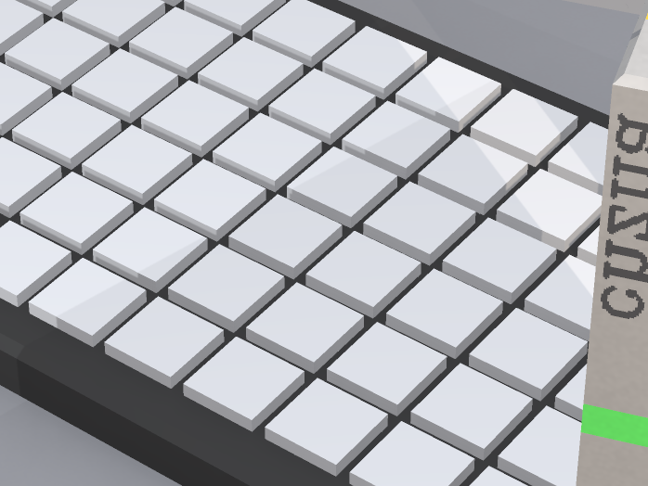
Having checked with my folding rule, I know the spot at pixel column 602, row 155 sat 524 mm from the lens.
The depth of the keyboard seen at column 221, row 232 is 508 mm.
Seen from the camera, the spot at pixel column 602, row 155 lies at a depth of 524 mm.
